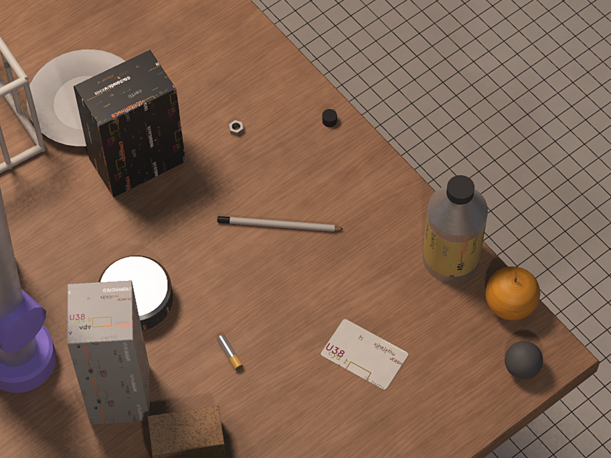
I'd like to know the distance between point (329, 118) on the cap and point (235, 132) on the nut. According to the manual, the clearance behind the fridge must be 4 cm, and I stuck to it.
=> about 12 cm
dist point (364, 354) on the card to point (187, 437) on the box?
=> about 23 cm
